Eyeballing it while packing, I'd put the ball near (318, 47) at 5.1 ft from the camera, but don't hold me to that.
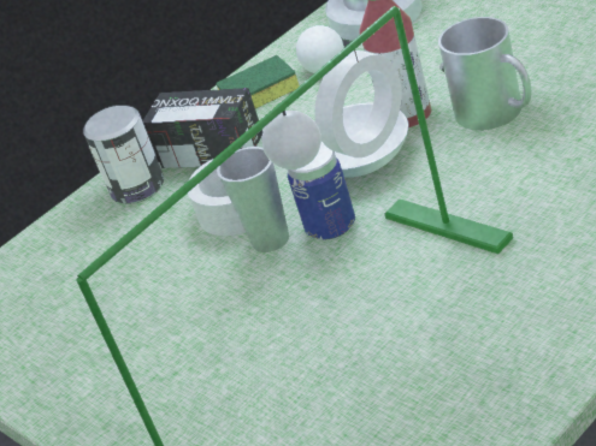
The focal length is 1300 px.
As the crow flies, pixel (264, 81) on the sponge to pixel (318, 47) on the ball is 0.3 ft.
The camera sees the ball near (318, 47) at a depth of 5.8 ft.
